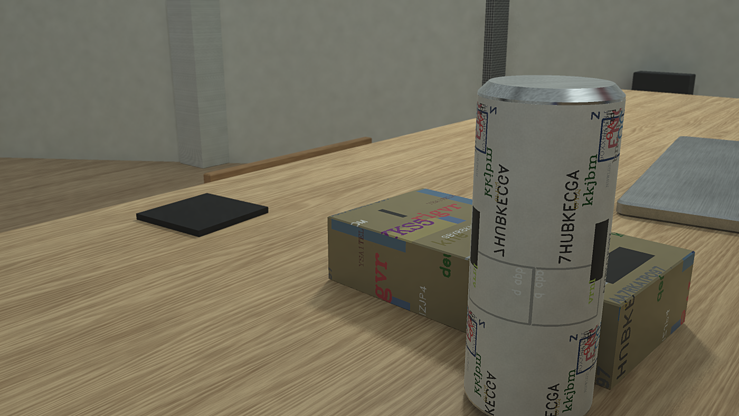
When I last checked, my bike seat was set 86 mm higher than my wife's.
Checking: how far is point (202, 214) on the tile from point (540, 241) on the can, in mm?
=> 340
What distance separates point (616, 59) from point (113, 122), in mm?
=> 2679
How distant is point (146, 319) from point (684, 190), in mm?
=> 438
